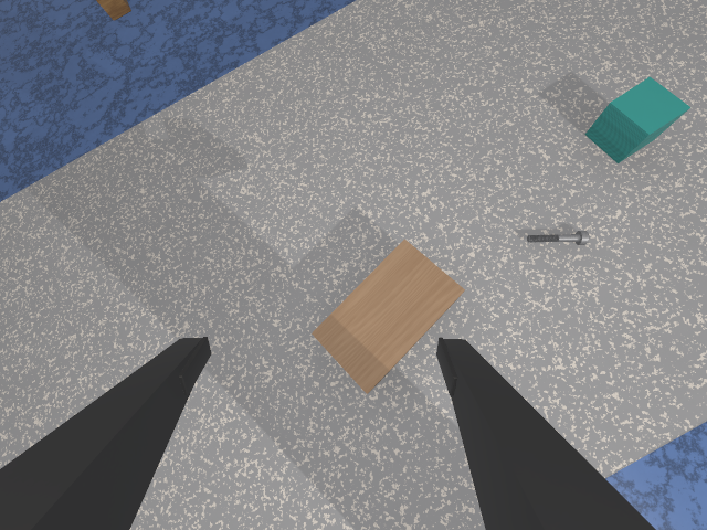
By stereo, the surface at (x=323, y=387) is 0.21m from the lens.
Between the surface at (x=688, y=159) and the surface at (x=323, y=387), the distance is 0.284m.
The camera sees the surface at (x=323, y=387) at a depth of 0.21m.
